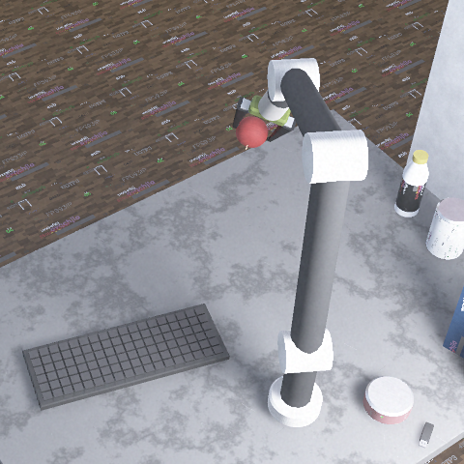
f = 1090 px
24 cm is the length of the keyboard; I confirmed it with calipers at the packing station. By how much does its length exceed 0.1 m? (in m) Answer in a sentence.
That would be 0.14 m.
